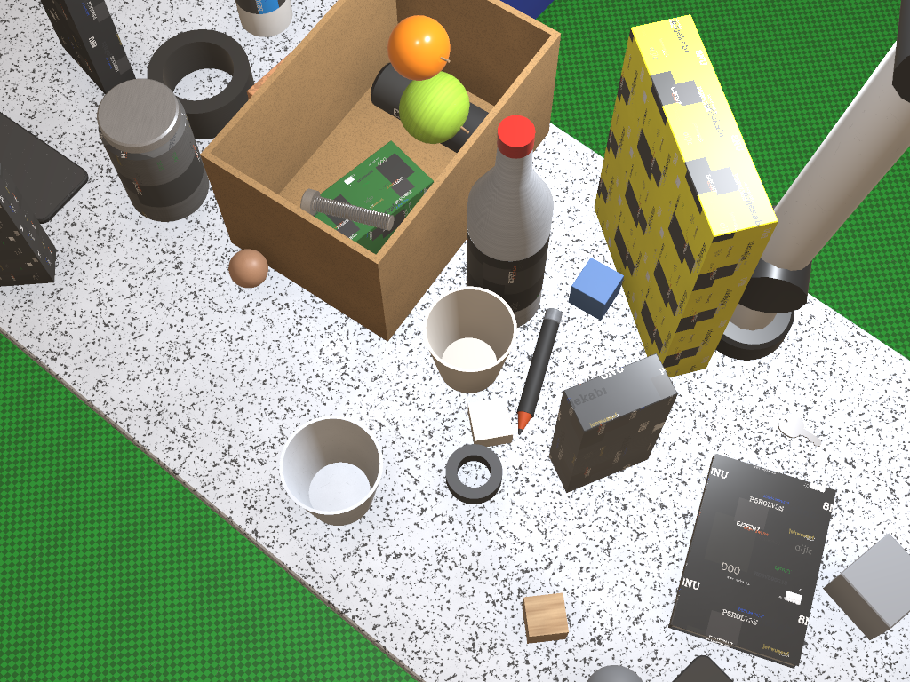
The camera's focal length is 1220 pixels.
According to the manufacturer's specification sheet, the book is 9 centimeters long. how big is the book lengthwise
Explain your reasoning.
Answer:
Actual size = 9.0 cm (your figure)
There's nothing to calculate: the length is 9.0 cm.
